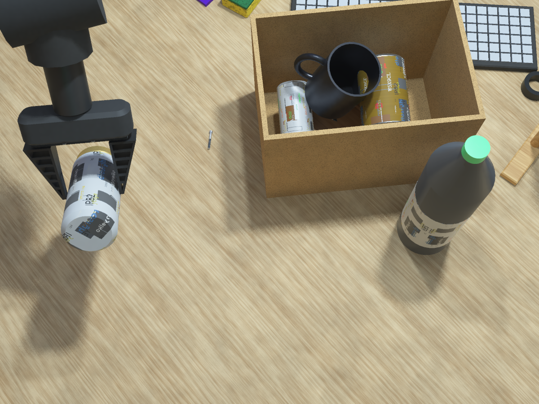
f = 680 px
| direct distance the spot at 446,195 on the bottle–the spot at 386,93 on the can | 22 centimeters. |
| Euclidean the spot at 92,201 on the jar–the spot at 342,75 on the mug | 46.5 centimeters. |
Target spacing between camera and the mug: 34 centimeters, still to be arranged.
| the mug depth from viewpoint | 108.2 centimeters. |
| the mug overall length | 12.4 centimeters. |
